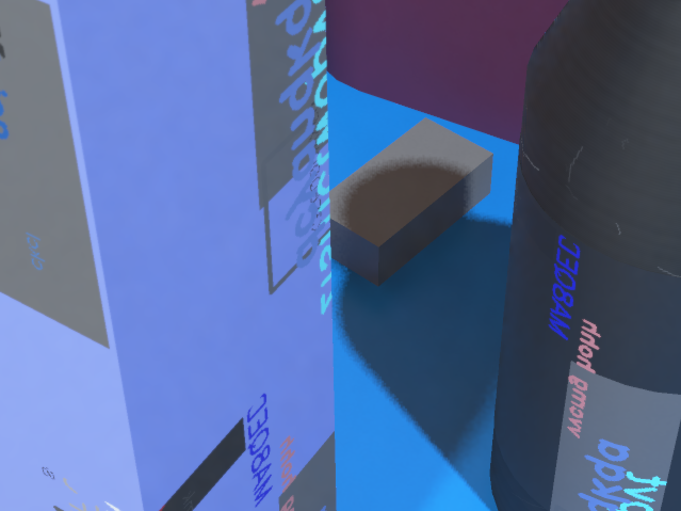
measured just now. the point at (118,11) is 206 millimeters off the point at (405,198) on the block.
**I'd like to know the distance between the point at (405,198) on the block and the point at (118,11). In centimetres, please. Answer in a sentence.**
A straight line from the point at (405,198) on the block to the point at (118,11) would be 20.6 cm long.

